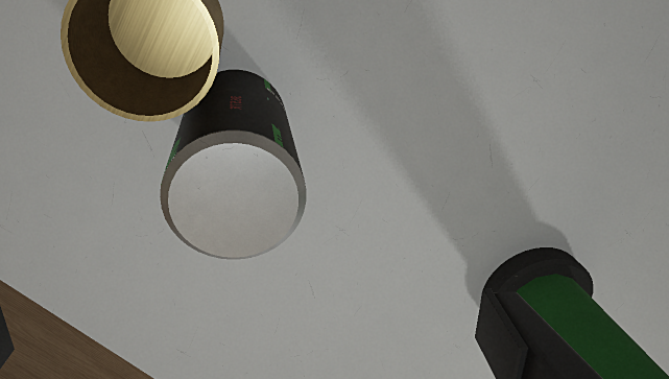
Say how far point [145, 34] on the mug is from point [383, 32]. 14.8 centimeters
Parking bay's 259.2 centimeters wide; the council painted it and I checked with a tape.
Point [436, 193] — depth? 37.7 centimeters
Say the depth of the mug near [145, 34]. 28.5 centimeters
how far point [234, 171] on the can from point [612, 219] 34.4 centimeters
